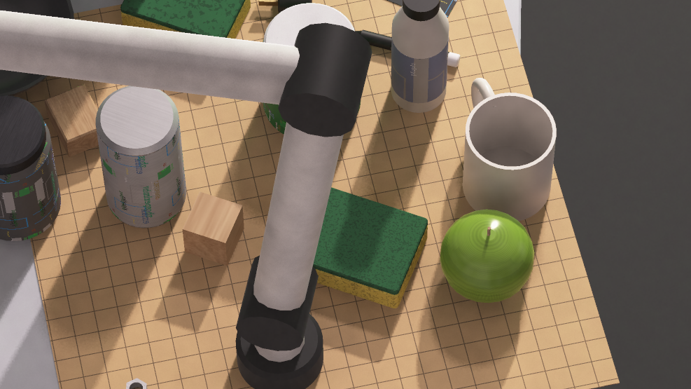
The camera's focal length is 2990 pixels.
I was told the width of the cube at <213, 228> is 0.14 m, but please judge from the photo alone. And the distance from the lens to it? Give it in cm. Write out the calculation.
True size: about 4.6 cm
Edge pixels: (187, 219), (239, 237)
Apparent size = sqrt((239 - 187)^2 + (237 - 219)^2) = 55 px
Distance from the camera = focal length * true size / apparent size = 2990 * 4.6 / 55 = 250.1 cm
